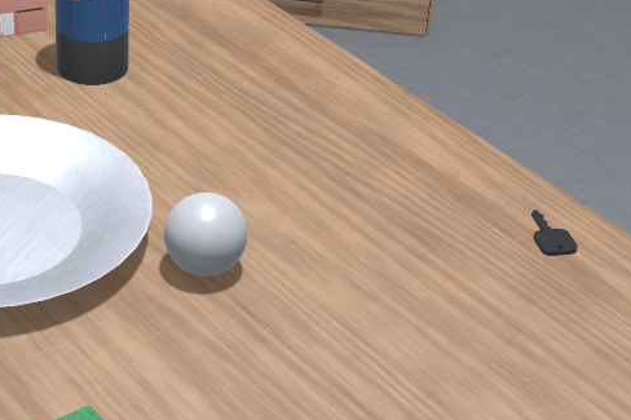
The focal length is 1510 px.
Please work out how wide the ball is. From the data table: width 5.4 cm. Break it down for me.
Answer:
Actual size = 5.4 cm (as stated)
No estimate is needed, so the answer is 5.4 cm.
